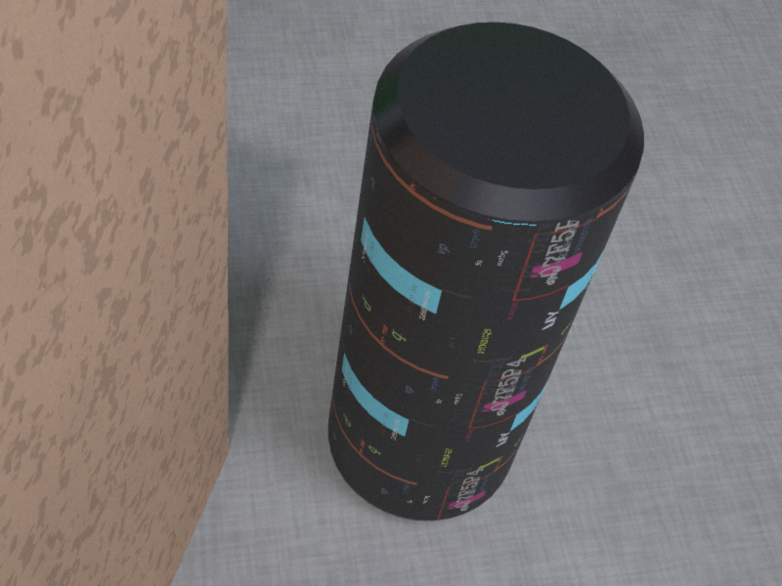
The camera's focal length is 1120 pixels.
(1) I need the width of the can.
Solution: Approximately 5.1 cm.
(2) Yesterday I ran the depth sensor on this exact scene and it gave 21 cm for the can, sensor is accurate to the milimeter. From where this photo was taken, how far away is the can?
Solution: Using the given value, 21 cm.
